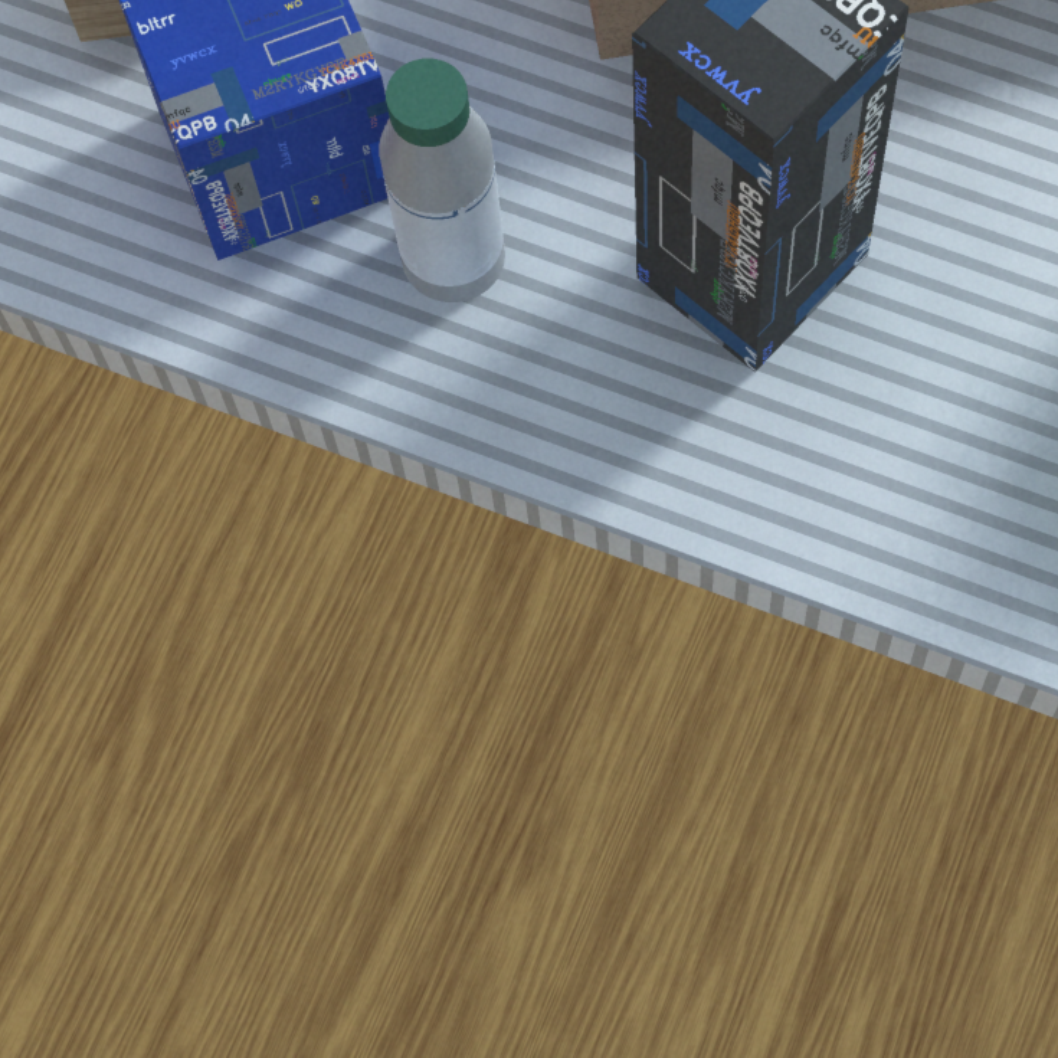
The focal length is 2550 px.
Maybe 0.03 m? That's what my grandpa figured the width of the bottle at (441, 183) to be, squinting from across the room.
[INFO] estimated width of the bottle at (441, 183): 0.042 m
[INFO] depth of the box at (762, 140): 0.867 m
